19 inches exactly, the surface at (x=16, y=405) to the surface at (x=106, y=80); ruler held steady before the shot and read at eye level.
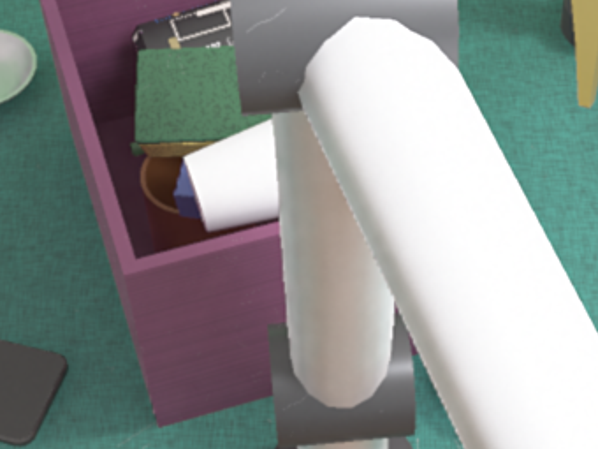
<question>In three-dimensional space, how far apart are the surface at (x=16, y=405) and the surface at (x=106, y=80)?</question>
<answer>19 inches.</answer>
